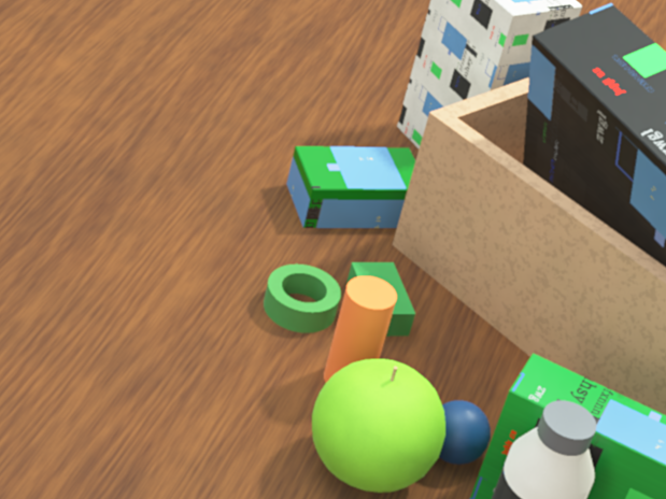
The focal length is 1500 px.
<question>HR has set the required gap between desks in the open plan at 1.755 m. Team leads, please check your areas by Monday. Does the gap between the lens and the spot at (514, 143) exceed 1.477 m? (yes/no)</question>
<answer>no</answer>
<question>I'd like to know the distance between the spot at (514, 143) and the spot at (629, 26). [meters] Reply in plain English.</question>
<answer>I get 0.161 m.</answer>
